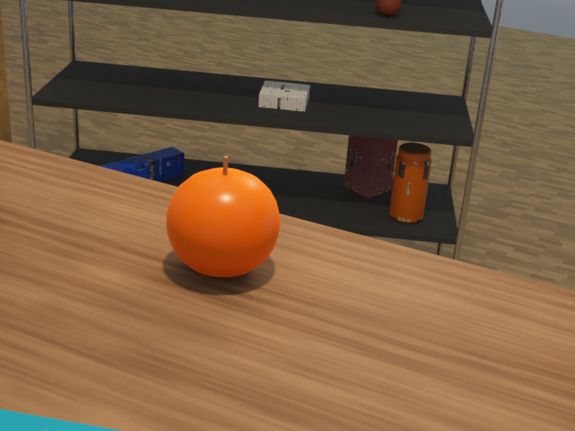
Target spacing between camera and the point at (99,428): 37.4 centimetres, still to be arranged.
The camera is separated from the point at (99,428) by 31.8 centimetres.
